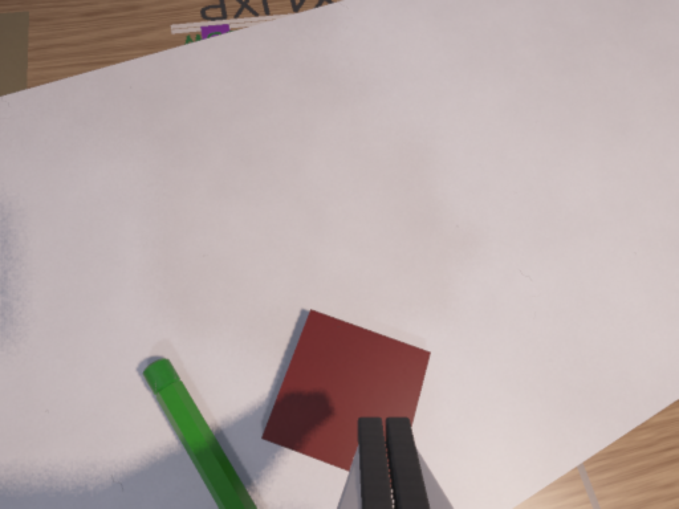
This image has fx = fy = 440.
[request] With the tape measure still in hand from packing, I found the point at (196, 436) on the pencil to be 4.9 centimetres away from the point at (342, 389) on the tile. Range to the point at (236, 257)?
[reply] around 17.1 centimetres
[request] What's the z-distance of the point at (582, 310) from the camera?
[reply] around 17.5 centimetres
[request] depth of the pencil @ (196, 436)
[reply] around 13.8 centimetres
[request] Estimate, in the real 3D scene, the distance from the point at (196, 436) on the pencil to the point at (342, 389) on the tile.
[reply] 4.9 centimetres
